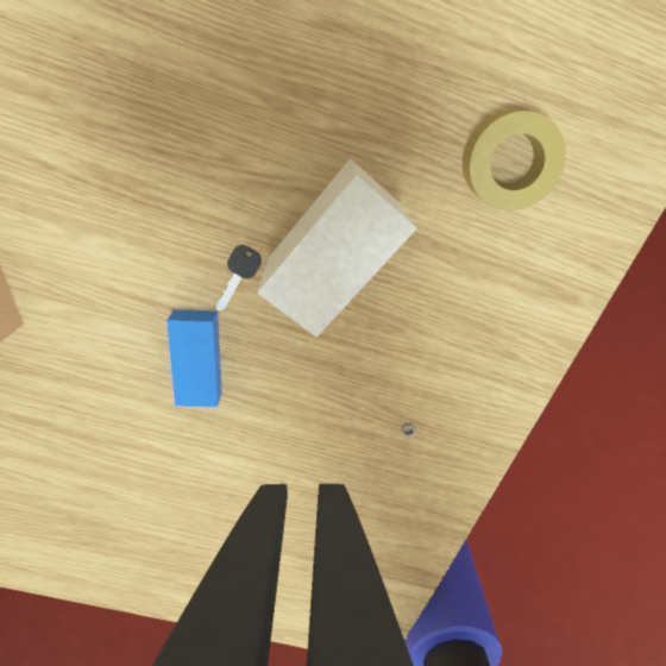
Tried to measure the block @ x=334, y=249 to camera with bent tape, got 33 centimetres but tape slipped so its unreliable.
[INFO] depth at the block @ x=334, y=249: 28 centimetres
